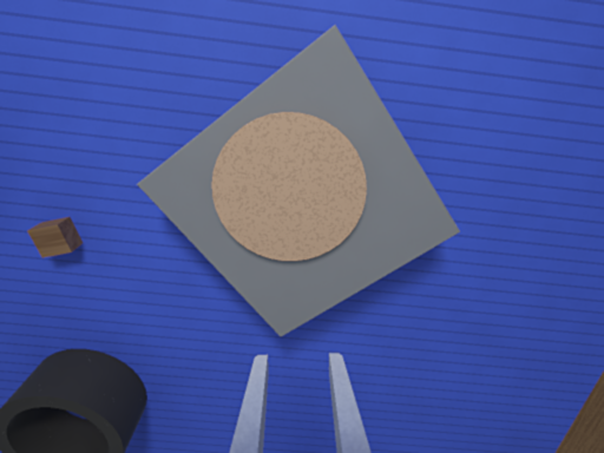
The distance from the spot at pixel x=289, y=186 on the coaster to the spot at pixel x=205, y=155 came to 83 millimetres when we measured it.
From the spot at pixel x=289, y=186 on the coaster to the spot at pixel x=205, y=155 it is 83 millimetres.
